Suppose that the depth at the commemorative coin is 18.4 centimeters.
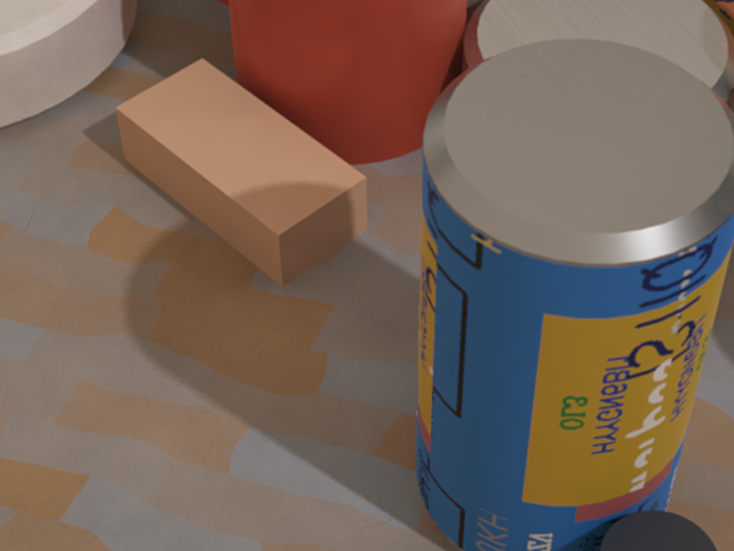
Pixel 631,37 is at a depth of 44.4 centimeters.
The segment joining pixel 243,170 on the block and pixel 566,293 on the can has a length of 17.1 centimeters.
